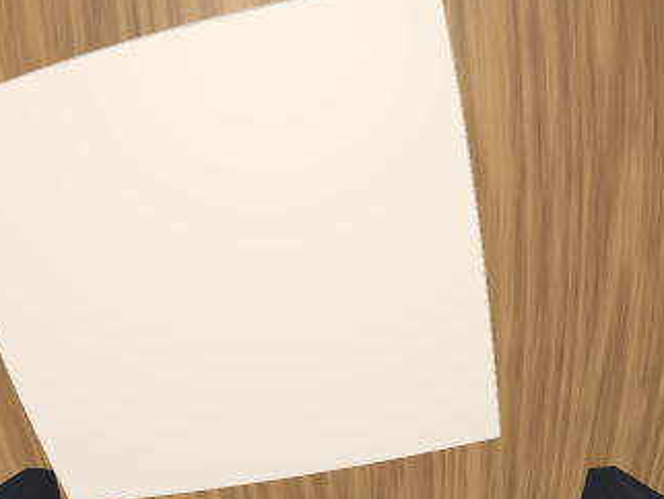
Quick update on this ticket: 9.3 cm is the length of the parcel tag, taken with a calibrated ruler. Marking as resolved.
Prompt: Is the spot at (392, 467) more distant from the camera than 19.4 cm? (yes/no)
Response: yes

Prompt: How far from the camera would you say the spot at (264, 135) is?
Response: approx. 17.3 cm

